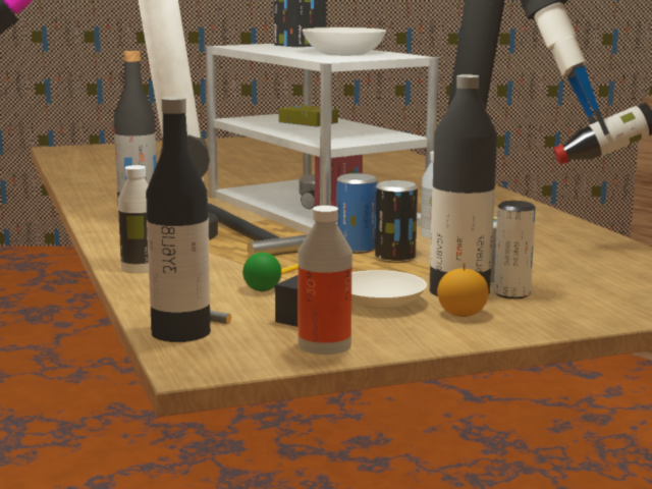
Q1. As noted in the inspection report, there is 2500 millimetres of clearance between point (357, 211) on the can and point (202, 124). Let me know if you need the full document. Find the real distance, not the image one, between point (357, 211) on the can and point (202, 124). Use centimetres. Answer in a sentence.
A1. From point (357, 211) on the can to point (202, 124) it is 250 cm.

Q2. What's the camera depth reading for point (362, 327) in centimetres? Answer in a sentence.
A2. The distance from the camera to point (362, 327) is 119 cm.

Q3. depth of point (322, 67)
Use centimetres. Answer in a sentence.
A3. The camera sees point (322, 67) at a depth of 149 cm.

